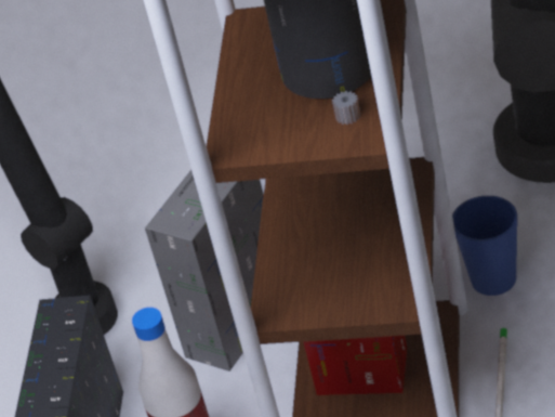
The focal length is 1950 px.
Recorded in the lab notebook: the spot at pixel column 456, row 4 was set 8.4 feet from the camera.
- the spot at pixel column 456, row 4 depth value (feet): 8.4
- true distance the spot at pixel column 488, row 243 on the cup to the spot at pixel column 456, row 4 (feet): 1.8
